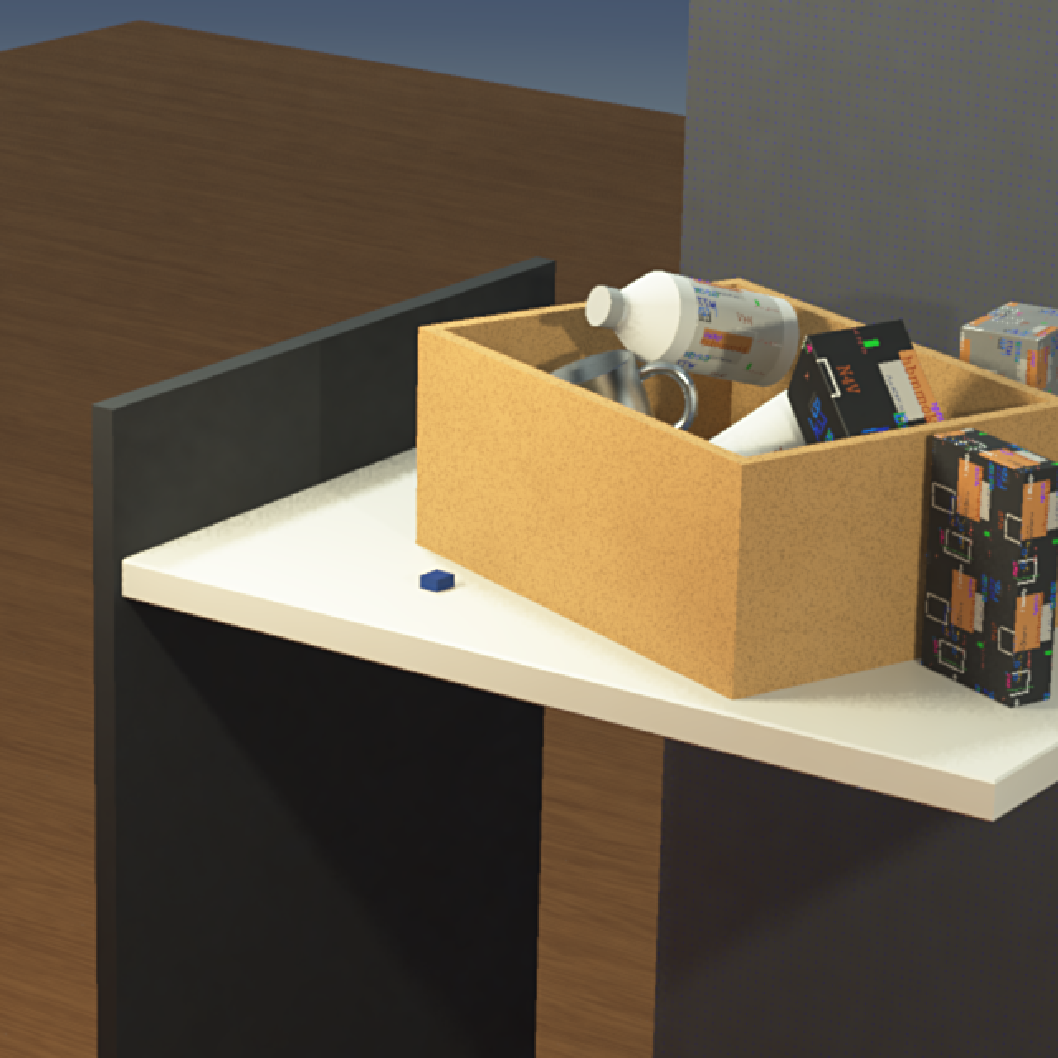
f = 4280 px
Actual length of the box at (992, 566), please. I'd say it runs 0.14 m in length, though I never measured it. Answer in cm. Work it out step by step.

Distance from the camera ≈ 296.3 cm
Endpoints: (985, 695), (999, 439)
Apparent span = √((999 - 985)² + (695 - 439)²) = 256 px
Real span = distance from the camera × apparent span / focal length = 296.3 × 256 / 4280 = 17.7 cm
